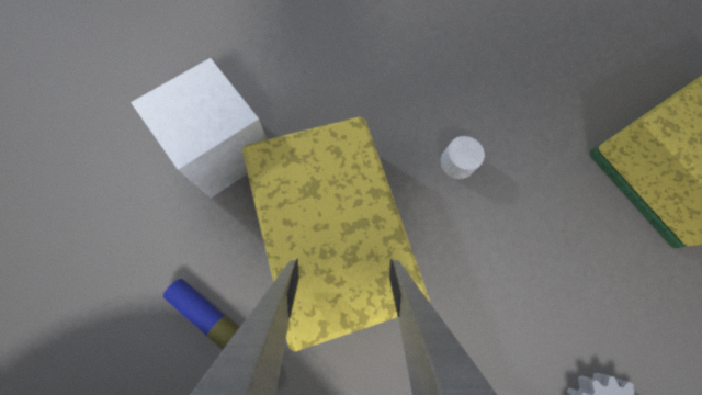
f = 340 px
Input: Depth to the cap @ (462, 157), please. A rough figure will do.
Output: 7 inches.
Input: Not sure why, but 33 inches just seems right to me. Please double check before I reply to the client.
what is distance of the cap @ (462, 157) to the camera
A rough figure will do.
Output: 7 inches.
